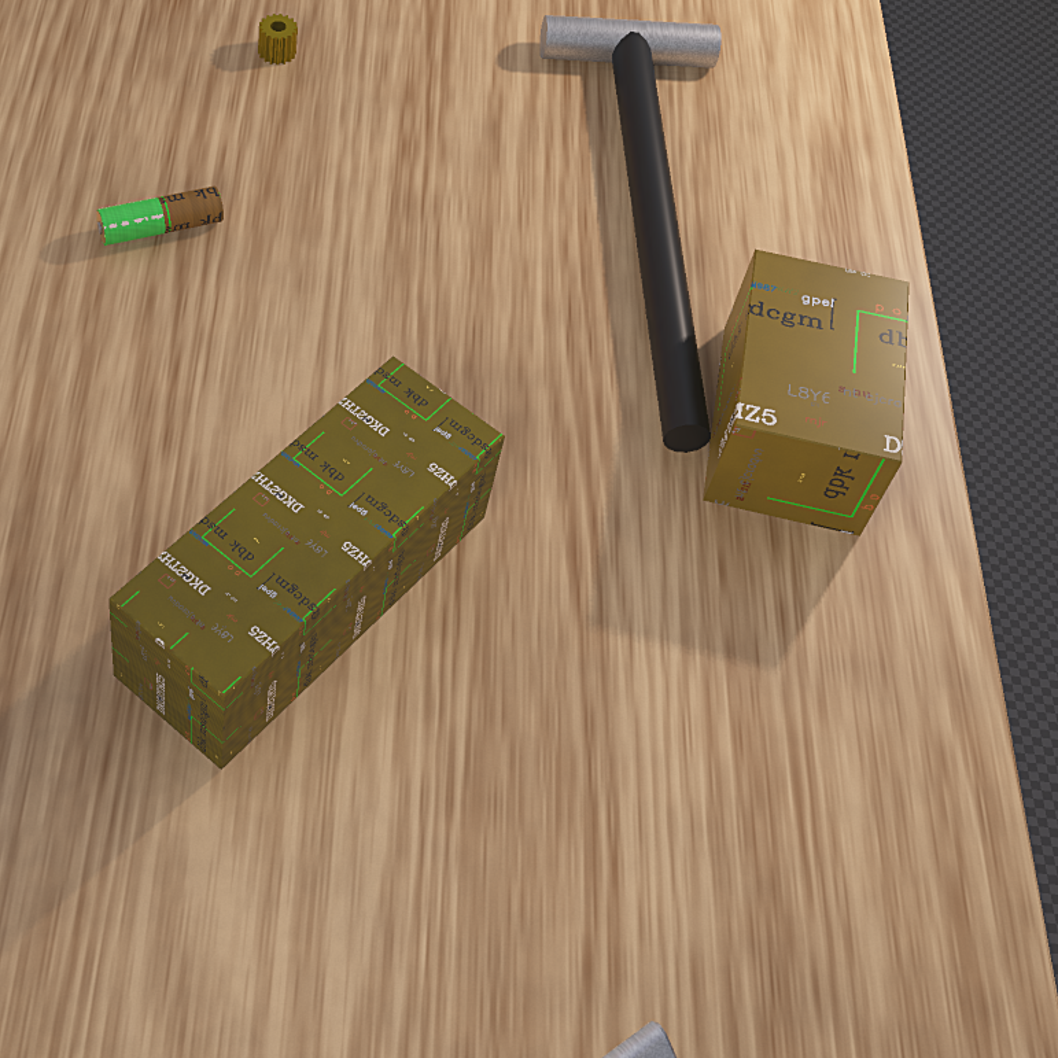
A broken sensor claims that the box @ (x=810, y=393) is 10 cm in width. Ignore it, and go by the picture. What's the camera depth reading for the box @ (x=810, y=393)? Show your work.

Actual size ~ 9.6 cm
Opposite edges: (719, 373), (903, 412)
Size in pixels = sqrt((903 - 719)**2 + (412 - 373)**2) = 188 px
Focal length ~ 1730 px
Distance = focal length * actual size / size in pixels = 1730 * 9.6 / 188 = 88.3 cm
